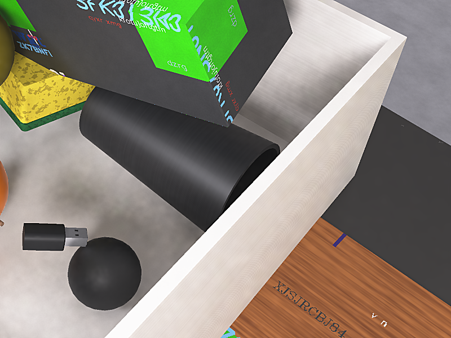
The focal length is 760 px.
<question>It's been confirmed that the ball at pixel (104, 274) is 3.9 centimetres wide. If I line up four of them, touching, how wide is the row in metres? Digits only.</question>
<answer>0.156</answer>
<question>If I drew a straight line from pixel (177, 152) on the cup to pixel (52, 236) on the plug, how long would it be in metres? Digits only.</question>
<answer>0.086</answer>
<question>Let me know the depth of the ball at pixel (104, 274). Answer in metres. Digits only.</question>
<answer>0.399</answer>
